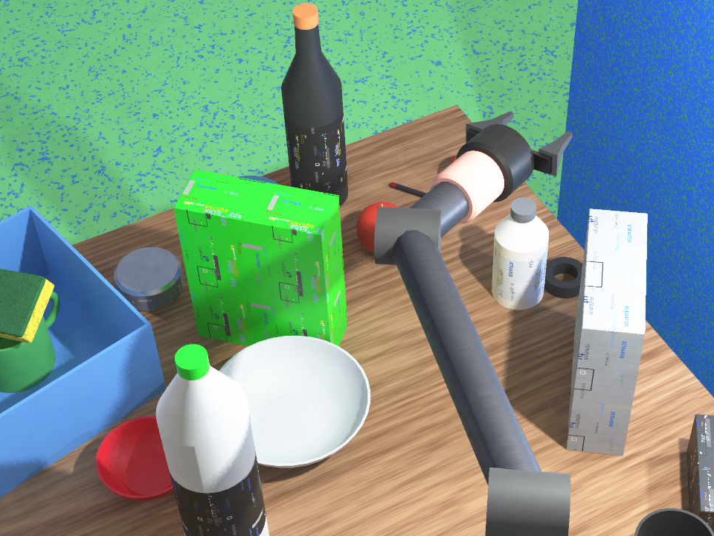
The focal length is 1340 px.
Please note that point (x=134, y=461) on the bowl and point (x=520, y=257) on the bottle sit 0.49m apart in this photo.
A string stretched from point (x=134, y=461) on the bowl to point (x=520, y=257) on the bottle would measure 0.49m.
